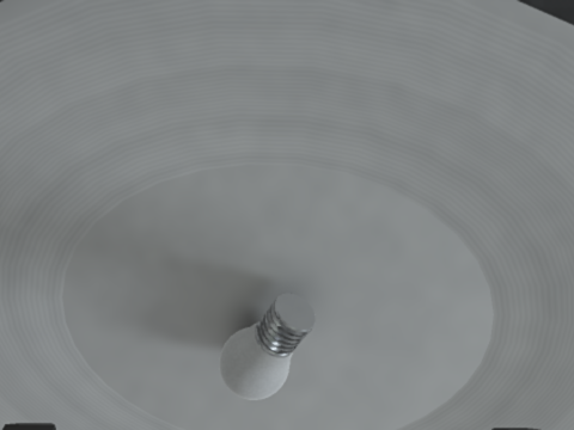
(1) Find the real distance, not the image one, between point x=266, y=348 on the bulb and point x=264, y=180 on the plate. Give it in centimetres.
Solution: Somewhere around 5.1 cm.
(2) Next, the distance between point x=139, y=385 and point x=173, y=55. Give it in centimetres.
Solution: roughly 14 cm
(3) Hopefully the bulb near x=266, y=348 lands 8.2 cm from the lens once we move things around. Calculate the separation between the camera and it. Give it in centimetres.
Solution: Depth: 14.6 cm.
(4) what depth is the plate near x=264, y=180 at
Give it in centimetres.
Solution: Maybe 13 cm.
